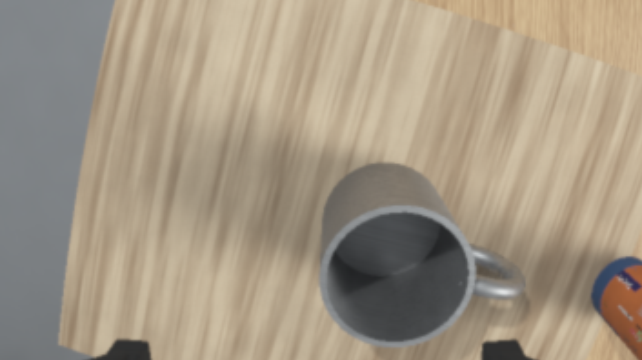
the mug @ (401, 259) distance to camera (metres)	0.33
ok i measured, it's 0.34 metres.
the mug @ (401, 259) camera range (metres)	0.34
